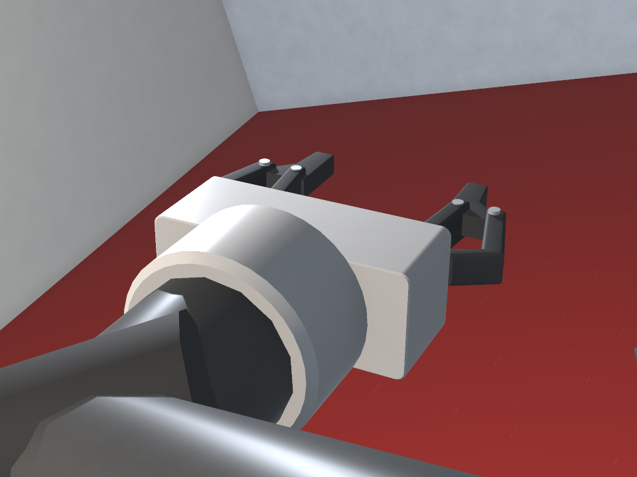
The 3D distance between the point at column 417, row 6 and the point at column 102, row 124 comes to 102 centimeters.
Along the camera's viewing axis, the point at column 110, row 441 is 25 centimeters out.
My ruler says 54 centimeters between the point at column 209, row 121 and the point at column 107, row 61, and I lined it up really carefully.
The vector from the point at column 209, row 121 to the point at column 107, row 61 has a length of 54 centimeters.
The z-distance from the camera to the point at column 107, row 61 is 364 centimeters.
